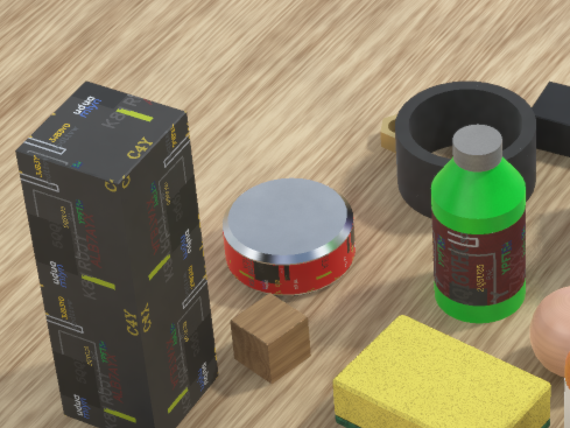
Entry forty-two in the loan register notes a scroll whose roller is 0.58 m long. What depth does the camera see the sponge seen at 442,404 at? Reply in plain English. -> Depth: 1.37 m.
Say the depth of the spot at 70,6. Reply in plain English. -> Maybe 1.77 m.
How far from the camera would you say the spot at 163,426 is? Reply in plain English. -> 1.41 m.
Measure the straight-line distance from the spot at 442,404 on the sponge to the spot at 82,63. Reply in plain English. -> I get 0.47 m.
